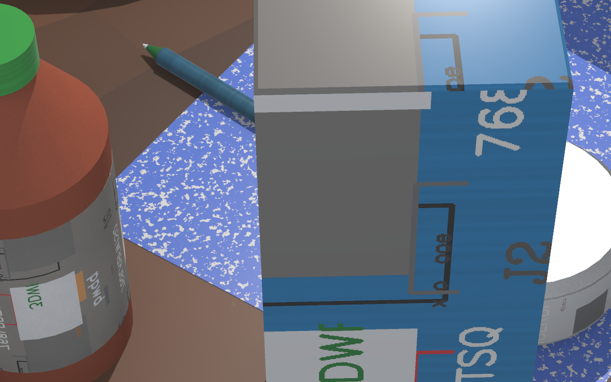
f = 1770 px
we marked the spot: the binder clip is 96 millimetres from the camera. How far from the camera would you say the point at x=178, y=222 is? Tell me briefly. Depth: 694 millimetres.
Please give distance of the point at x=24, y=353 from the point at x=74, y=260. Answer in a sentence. That's roughly 46 millimetres.
